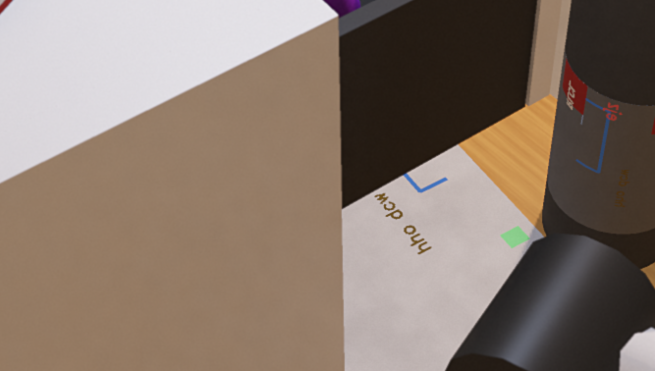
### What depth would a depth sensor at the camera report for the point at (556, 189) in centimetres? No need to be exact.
Approx. 93cm.

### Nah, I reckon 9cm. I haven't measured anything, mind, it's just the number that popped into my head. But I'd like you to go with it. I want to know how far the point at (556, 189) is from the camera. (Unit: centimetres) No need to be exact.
Approx. 93cm.

